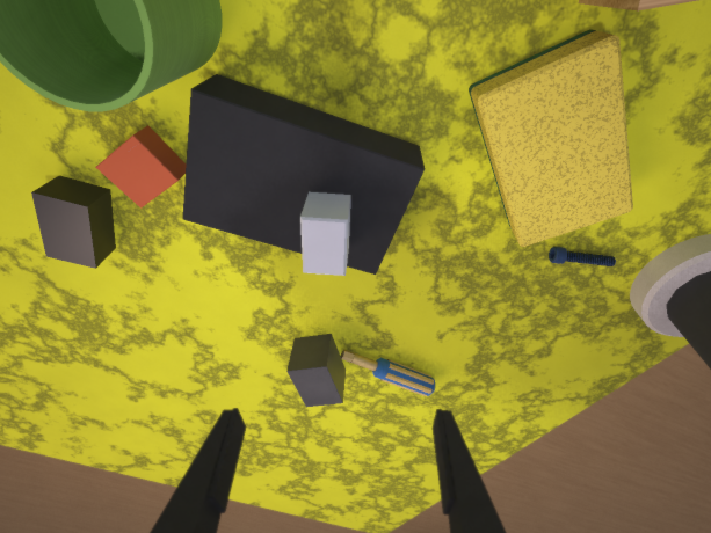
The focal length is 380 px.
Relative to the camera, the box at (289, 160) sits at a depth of 20.8 cm.
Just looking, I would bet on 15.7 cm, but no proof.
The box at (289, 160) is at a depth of 20.8 cm.
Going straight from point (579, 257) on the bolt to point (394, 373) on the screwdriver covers 18.4 cm.
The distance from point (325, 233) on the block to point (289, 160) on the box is 4.7 cm.
